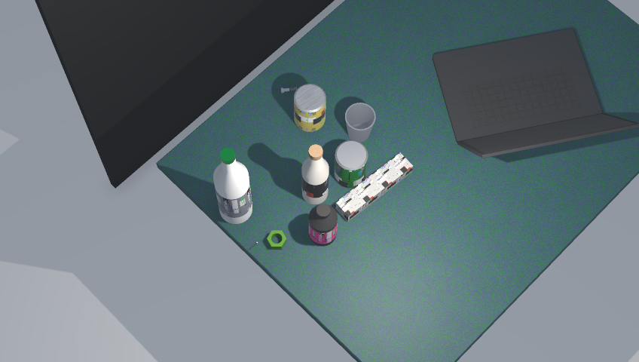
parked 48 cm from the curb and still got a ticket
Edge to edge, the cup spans 7 cm.
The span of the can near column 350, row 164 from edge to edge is 7 cm.
